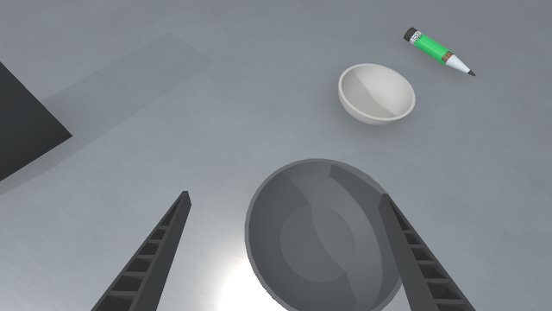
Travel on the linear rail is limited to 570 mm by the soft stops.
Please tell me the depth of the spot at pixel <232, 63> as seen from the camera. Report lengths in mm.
About 332 mm.
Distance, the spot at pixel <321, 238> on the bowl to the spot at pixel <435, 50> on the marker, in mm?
About 291 mm.
